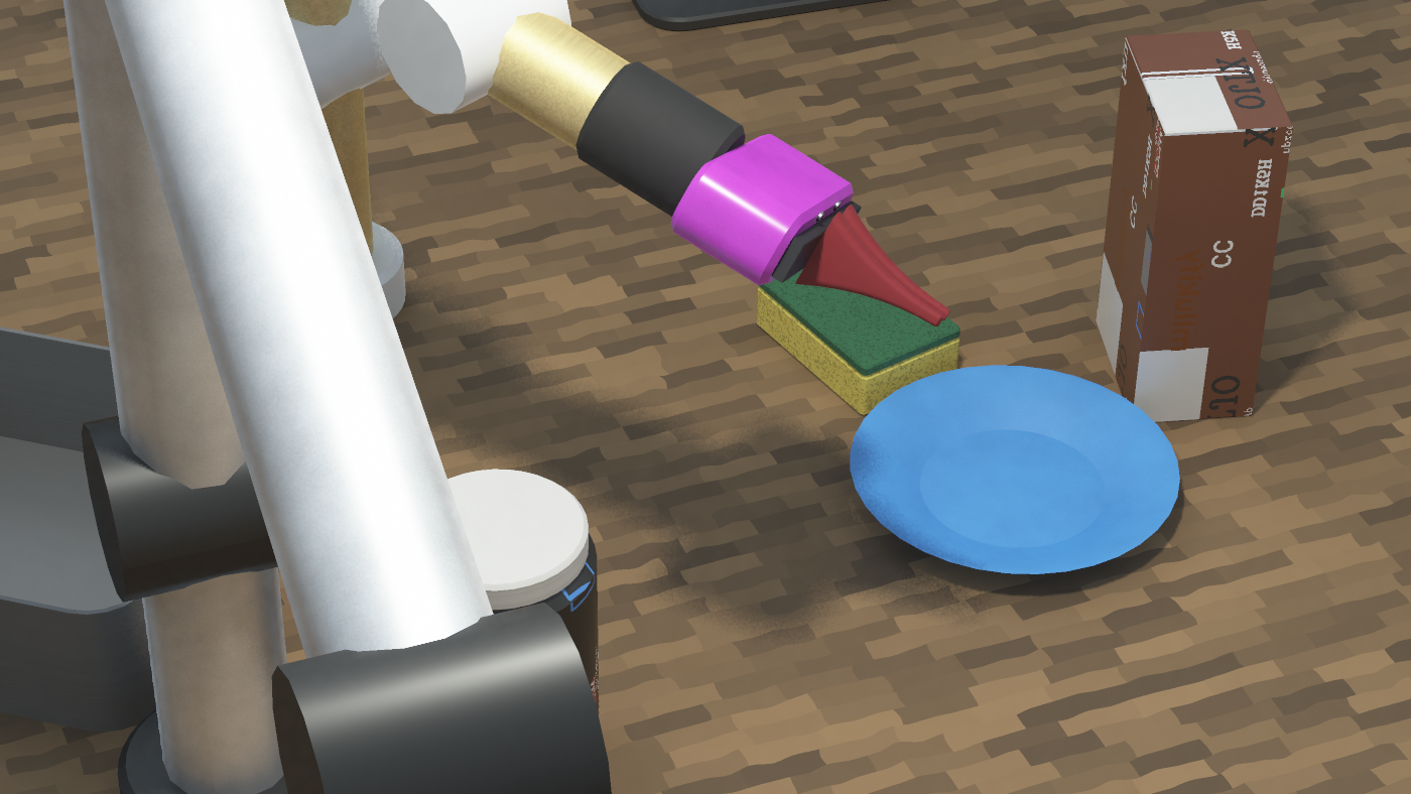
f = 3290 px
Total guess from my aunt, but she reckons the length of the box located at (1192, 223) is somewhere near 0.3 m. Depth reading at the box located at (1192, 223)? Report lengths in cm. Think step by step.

Real size ≈ 20.6 cm
Opposite edges: (1174, 420), (1214, 31)
Size in the image = √((1214 − 1174)² + (420 − 31)²) = 391 px
Depth = focal length × real size ÷ size in the image = 3290 × 20.6 ÷ 391 = 173.3 cm
